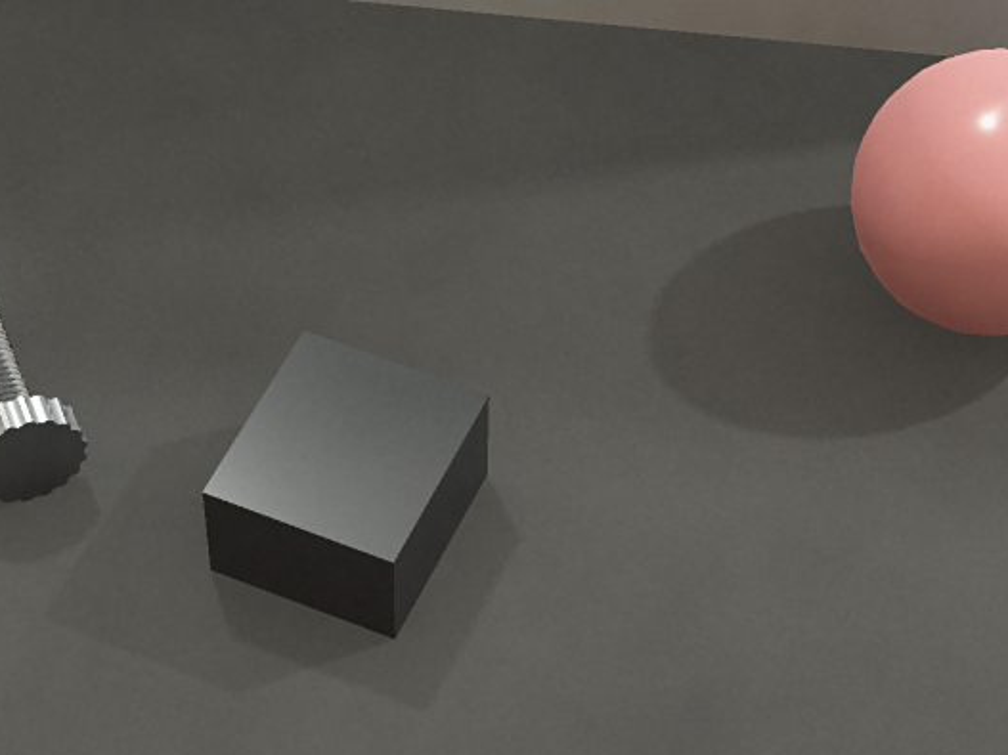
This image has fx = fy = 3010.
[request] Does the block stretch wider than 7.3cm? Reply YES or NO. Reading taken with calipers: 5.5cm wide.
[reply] NO
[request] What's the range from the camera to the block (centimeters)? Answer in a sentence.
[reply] Along the camera's viewing axis, the block is 66.5cm out.
